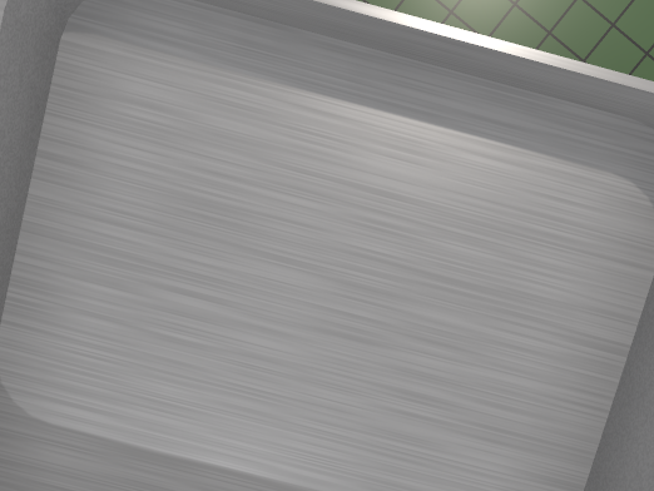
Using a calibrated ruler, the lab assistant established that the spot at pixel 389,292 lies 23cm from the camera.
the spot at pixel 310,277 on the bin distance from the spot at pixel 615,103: 11.8cm
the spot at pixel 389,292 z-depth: 23cm
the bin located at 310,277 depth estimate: 22.9cm
